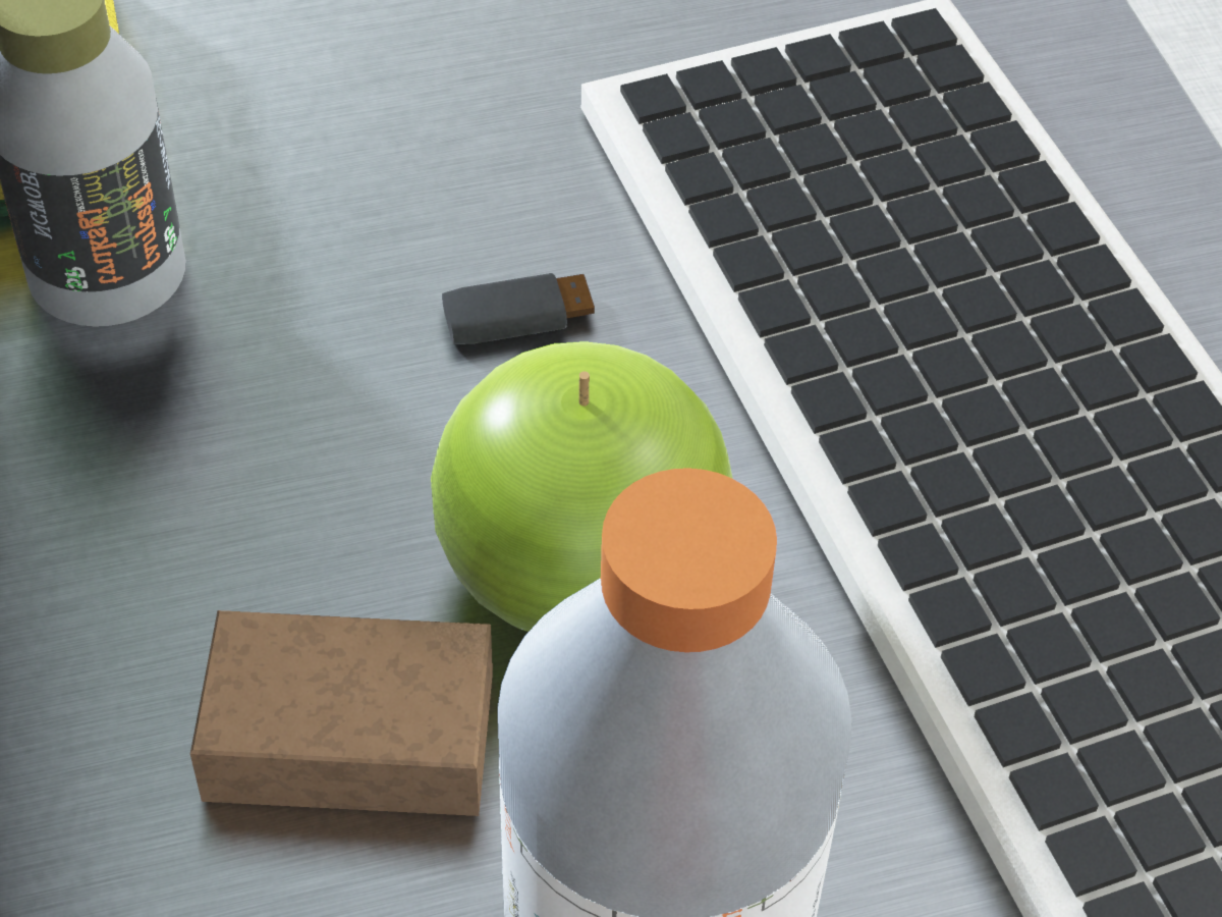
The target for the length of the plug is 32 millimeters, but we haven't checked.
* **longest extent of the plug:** 44 millimeters
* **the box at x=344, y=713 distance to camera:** 546 millimeters
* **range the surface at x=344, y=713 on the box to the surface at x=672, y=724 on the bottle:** 173 millimeters
